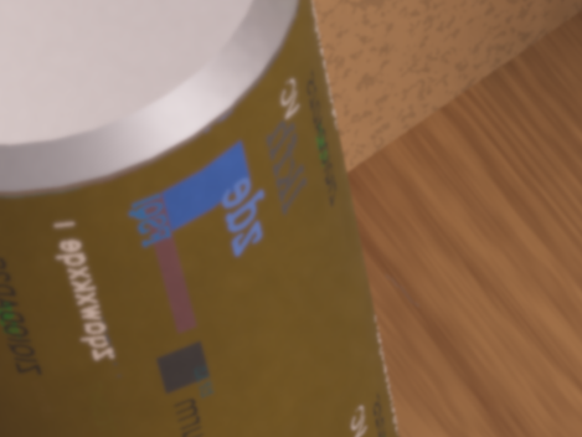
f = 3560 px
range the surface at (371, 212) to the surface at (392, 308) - 0.8in
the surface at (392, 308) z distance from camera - 22in
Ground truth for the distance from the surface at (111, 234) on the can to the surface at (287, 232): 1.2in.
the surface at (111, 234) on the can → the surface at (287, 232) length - 1.2in
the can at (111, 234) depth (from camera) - 17.6in
